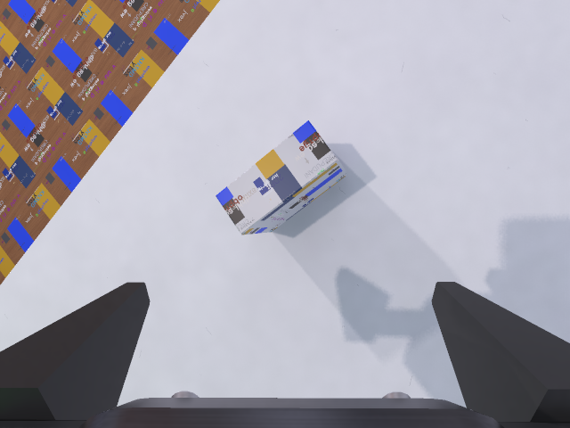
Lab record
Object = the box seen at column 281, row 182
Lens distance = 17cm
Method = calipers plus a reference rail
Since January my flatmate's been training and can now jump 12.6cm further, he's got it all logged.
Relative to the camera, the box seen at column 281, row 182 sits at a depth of 17cm.
